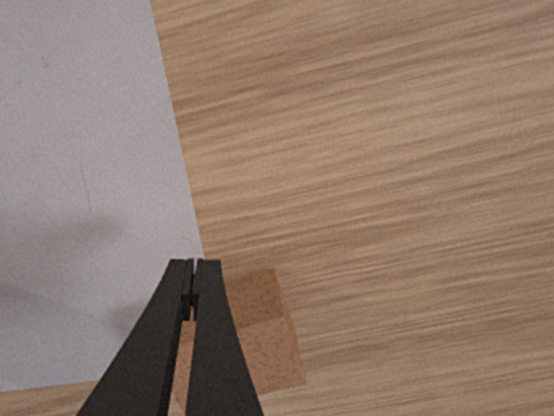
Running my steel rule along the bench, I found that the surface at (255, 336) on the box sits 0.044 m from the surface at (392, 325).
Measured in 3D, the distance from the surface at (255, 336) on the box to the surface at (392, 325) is 0.044 m.
